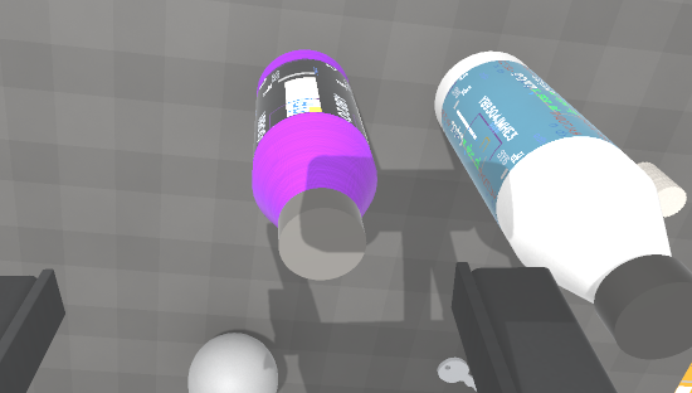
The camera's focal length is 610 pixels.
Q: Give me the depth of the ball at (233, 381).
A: 36.3 cm
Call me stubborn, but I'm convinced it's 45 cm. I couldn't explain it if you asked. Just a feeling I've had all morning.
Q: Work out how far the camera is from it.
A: 36.3 cm
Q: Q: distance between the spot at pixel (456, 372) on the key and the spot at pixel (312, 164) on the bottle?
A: 27.3 cm
